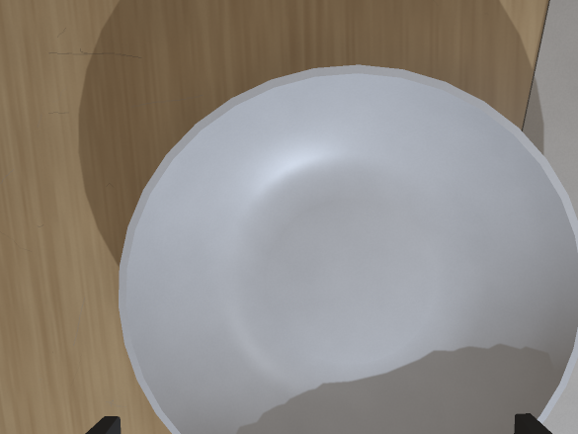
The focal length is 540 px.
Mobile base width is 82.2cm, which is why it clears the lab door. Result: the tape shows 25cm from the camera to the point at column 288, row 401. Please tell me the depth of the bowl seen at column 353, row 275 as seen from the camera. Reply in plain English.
That's 24.3cm.
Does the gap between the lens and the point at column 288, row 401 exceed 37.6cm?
No
